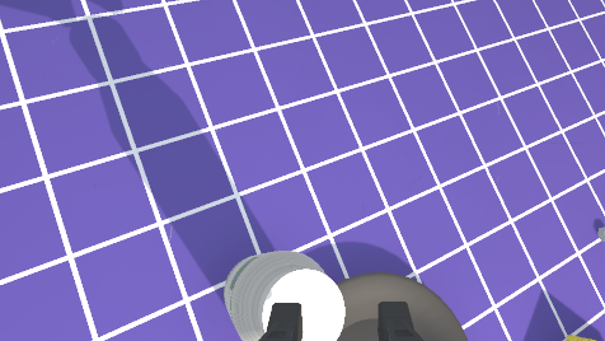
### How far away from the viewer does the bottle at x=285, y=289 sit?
14.3 cm

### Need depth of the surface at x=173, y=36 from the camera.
29.6 cm

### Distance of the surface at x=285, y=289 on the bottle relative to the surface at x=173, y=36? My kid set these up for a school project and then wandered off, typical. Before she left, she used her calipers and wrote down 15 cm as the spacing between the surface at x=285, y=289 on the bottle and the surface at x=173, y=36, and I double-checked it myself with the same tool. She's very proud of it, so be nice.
15 cm

